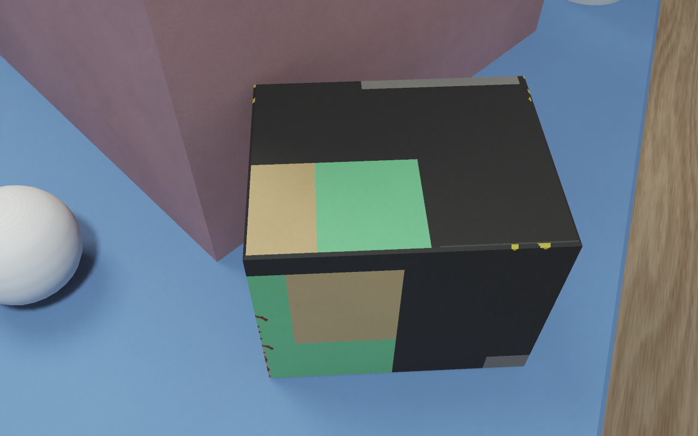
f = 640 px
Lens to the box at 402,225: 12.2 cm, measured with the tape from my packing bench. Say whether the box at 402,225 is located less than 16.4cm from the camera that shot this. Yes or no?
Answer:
Yes.
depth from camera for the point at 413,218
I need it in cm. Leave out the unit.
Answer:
12.3
